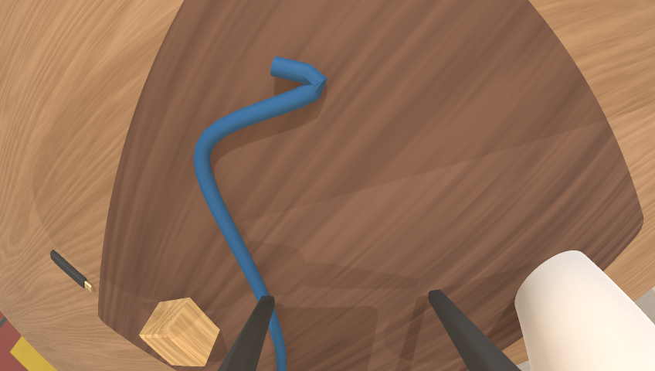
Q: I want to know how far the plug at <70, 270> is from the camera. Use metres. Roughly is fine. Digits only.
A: 0.16
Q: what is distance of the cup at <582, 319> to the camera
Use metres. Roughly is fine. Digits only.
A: 0.08
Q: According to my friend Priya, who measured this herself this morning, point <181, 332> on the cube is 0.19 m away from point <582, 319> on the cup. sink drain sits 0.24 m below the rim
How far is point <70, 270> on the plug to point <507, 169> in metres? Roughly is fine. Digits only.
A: 0.28
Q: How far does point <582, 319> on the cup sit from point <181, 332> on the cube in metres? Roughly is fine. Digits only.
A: 0.19
